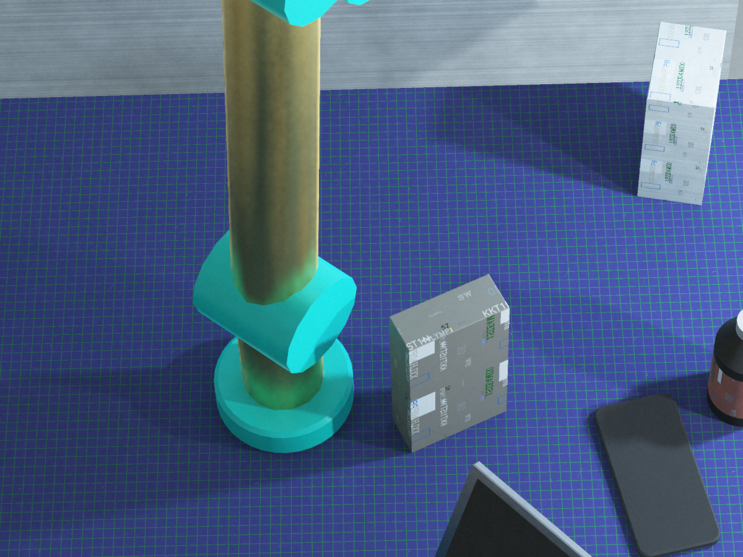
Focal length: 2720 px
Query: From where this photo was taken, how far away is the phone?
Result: Roughly 2.4 meters
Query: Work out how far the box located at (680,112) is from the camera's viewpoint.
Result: Roughly 2.44 meters
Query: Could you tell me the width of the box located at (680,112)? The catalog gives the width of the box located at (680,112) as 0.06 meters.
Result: 0.06 meters
